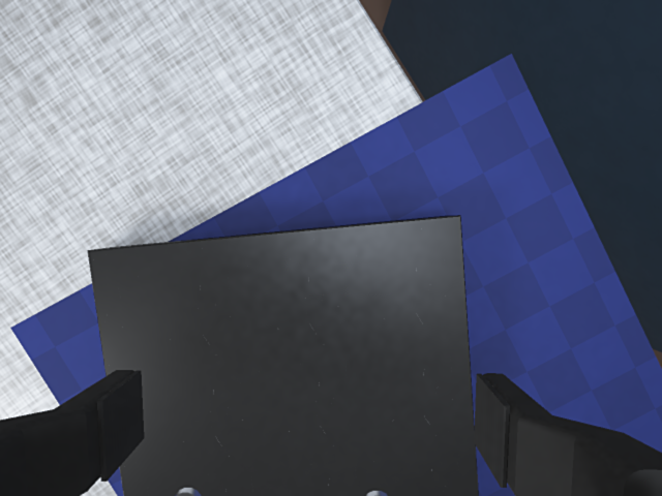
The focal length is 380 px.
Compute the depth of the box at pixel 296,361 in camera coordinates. Approximately 9.2 inches
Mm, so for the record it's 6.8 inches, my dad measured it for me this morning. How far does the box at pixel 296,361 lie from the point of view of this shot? 6.8 inches
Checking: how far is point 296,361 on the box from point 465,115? Approximately 5.6 inches
